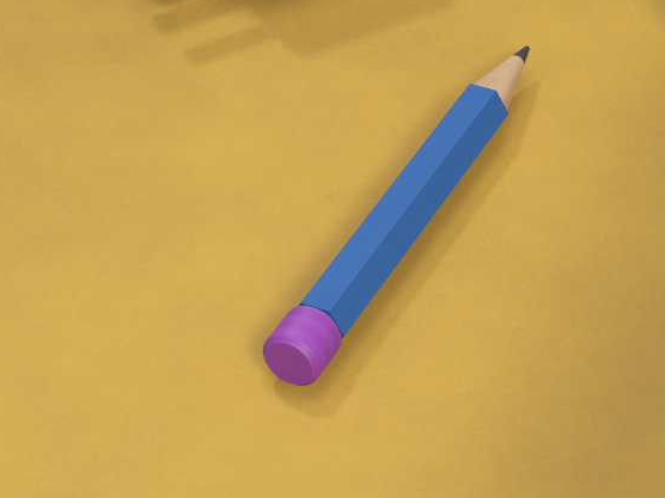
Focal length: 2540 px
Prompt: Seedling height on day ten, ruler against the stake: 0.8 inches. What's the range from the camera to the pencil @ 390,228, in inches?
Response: Approx. 17.6 inches.

